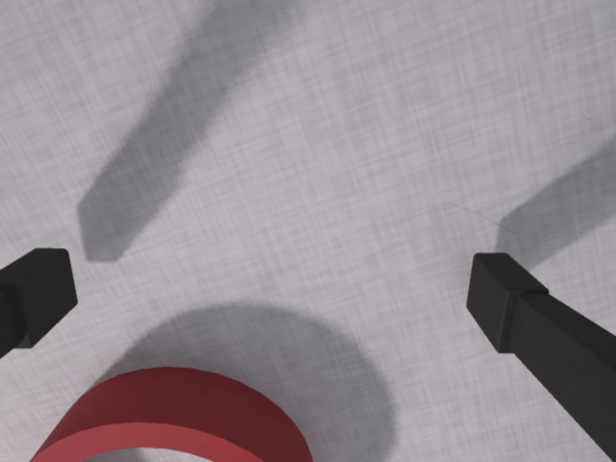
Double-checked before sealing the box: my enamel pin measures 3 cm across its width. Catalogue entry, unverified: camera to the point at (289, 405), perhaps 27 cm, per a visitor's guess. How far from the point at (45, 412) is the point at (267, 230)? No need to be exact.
10 cm
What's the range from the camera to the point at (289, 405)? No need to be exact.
14 cm
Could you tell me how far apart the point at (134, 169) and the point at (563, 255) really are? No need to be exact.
12 cm
